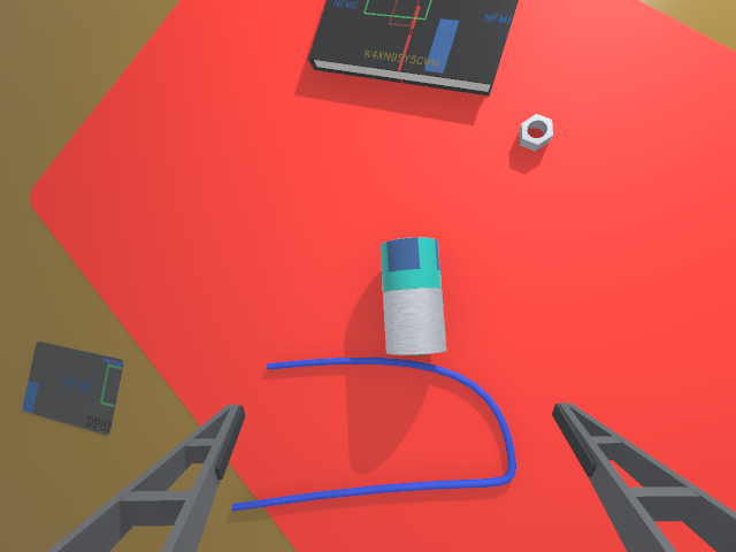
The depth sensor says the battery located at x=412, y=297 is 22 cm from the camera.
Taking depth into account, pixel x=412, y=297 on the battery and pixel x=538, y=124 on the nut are 15.1 cm apart.
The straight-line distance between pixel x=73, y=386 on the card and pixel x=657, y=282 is 46.4 cm.
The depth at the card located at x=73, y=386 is 32 cm.
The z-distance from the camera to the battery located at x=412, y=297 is 22 cm.
